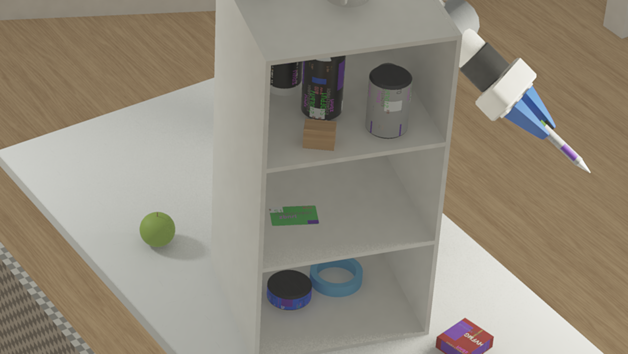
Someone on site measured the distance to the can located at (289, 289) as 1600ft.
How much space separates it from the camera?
That 1600ft doesn't fit this picture. I'd estimate 11.7ft.
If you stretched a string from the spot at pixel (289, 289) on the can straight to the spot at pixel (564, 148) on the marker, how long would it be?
I get 1.9ft.
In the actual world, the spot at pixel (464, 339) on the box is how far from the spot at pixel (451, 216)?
Straight line: 6.1ft.
